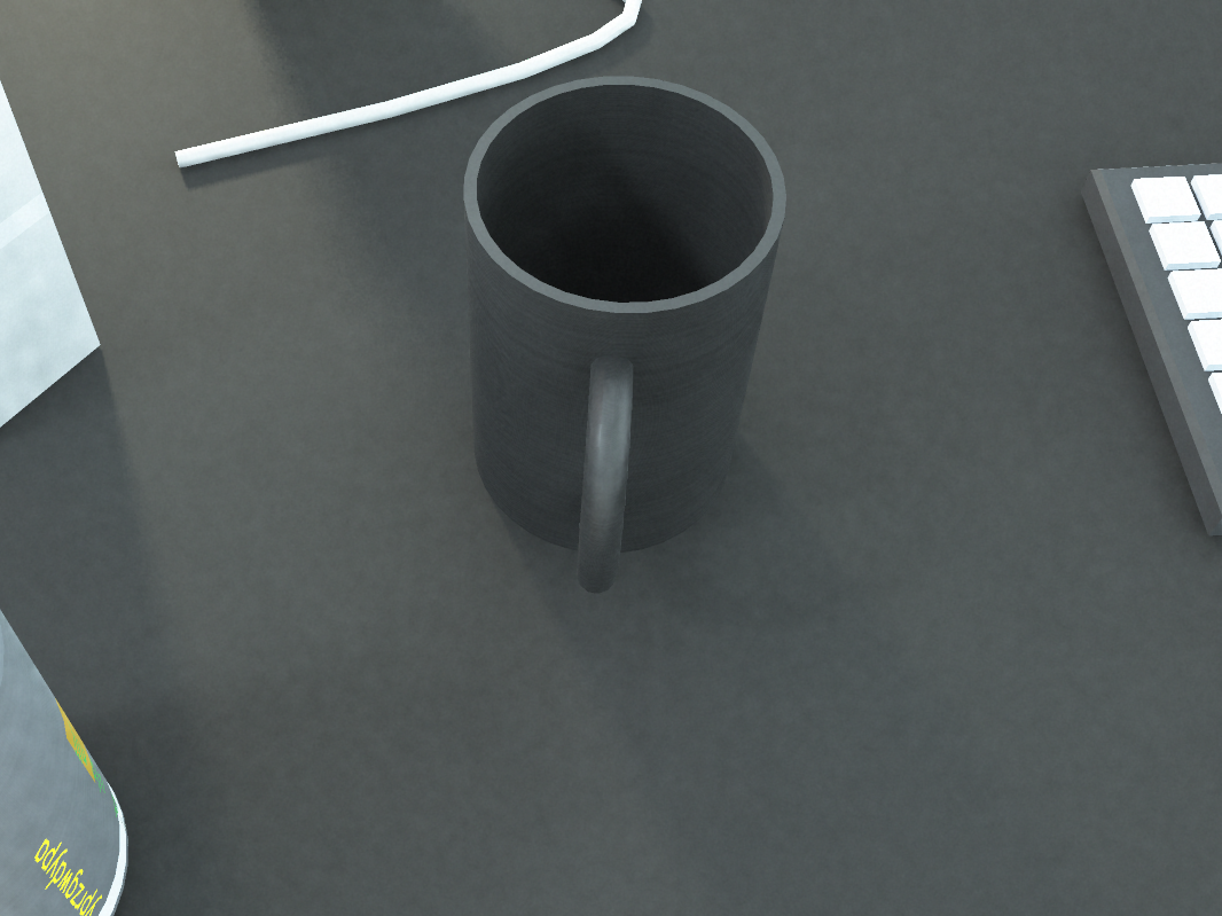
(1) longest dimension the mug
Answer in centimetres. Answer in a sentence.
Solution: My estimate is 12.8 centimetres.
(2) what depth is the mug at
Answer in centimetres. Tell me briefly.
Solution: Close to 41.1 centimetres.
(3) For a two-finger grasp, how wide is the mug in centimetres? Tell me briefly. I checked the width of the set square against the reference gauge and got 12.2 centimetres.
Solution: 7.1 centimetres or so.
